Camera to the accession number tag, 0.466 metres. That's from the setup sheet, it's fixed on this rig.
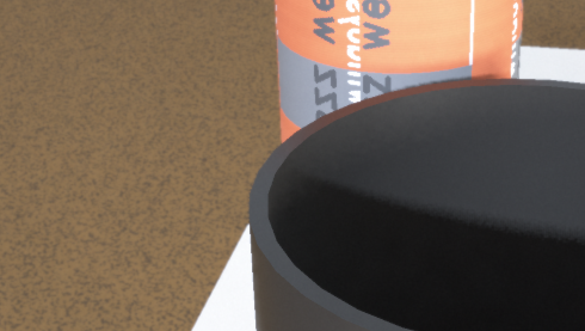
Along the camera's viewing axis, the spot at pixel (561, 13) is 1.391 metres out.
